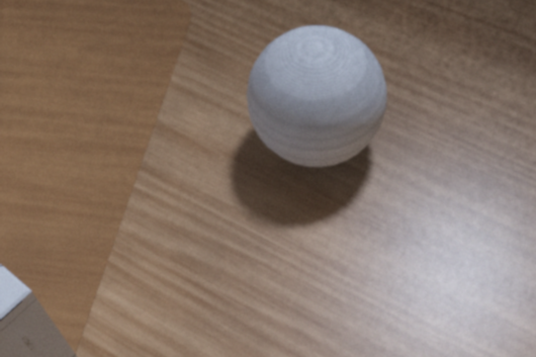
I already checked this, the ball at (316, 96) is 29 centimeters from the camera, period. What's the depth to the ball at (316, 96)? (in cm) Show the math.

Distance = 29.0 cm (as stated)
No estimate is needed, so the answer is 29.0 cm.
